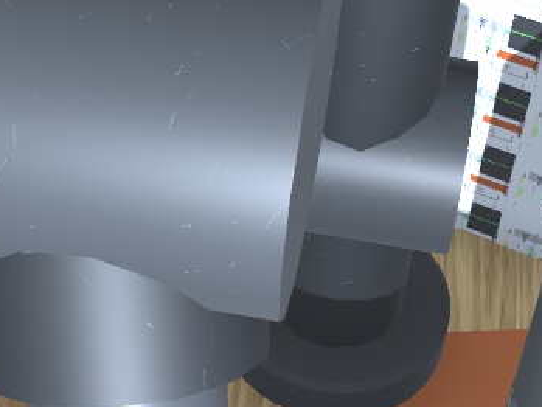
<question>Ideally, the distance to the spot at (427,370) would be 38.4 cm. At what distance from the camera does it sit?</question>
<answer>Close to 90.5 cm.</answer>
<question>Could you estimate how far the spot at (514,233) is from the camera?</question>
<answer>The depth is 97.8 cm.</answer>
